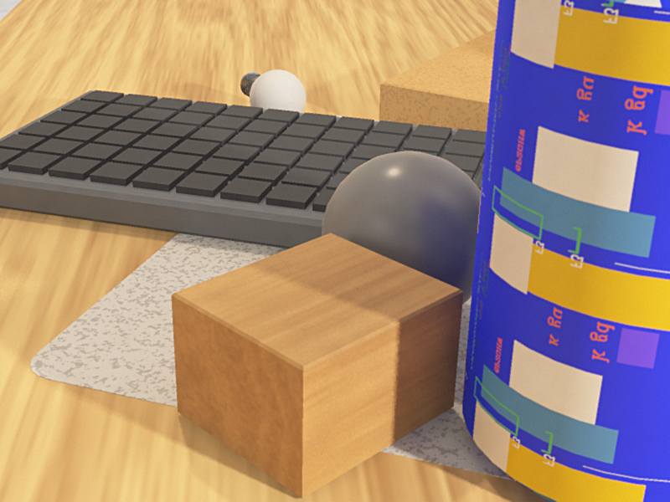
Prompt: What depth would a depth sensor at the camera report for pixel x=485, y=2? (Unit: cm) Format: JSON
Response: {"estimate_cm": 83.4}

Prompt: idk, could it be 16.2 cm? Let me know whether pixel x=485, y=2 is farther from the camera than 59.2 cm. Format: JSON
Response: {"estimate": true}

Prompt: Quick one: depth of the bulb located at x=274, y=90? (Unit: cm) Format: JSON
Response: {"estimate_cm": 50.1}

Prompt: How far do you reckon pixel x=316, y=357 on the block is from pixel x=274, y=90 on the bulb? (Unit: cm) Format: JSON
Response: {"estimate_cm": 28.6}

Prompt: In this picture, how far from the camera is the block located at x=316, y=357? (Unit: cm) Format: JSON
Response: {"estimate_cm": 23.6}

